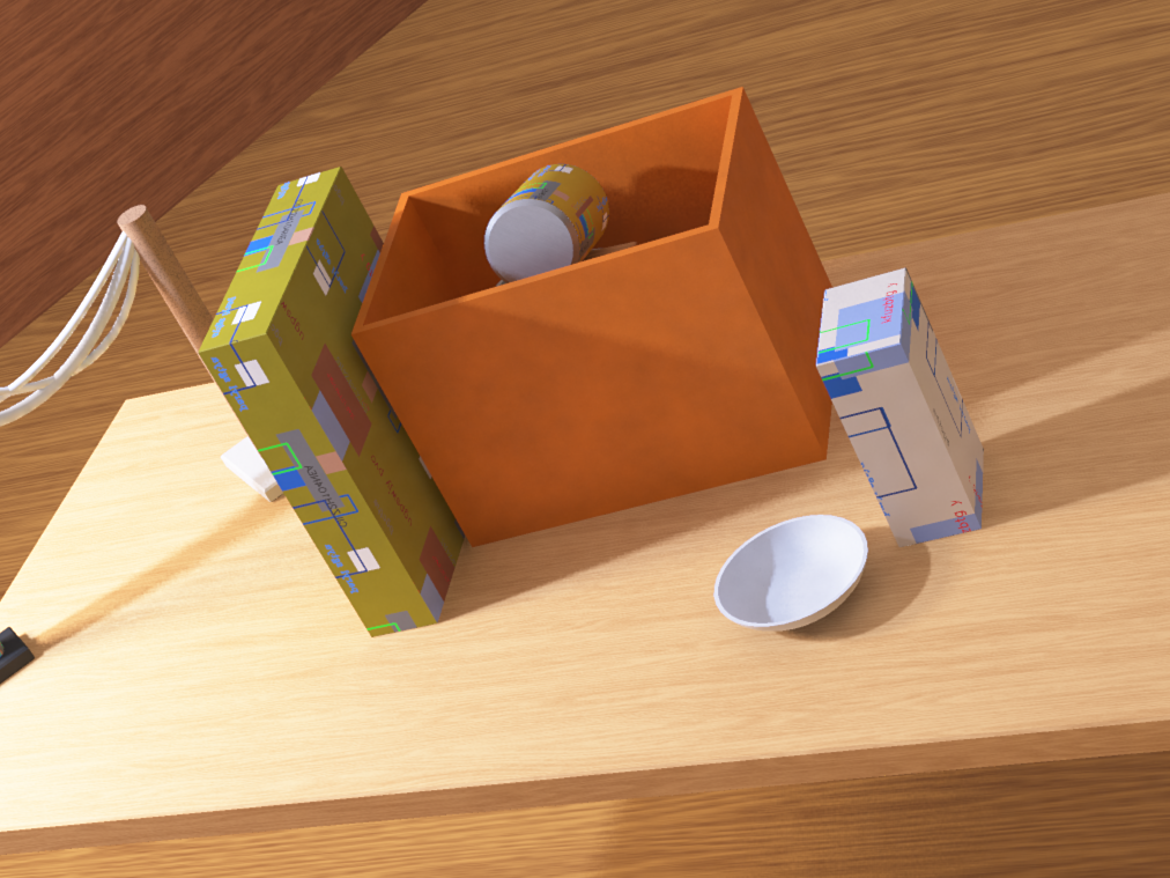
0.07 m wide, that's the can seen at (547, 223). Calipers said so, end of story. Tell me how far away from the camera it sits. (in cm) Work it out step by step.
Actual size = 7.0 cm (your figure)
Edge pixels: (513, 194), (581, 261)
Size in pixels = √((581 - 513)² + (261 - 194)²) = 95 px
Focal length ≈ 2570 px
Distance = focal length · actual size / size in pixels = 2570 · 7.0 / 95 = 189.4 cm
